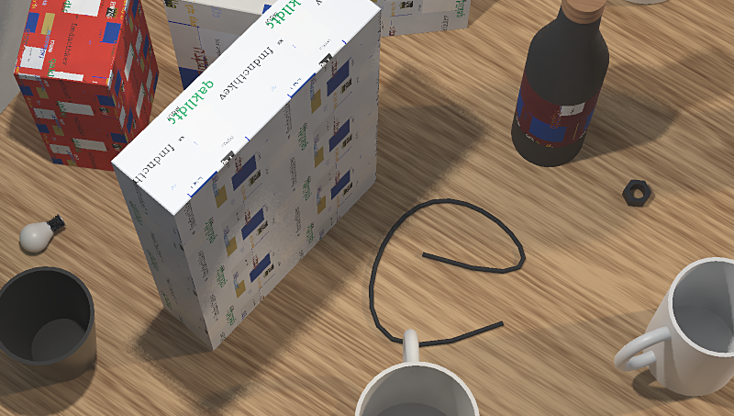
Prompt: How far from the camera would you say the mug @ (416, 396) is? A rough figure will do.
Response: about 117 centimetres

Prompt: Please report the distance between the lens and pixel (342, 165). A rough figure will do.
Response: about 116 centimetres

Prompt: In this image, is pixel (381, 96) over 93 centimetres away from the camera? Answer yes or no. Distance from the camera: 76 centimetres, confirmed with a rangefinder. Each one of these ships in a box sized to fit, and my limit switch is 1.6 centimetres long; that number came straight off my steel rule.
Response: no

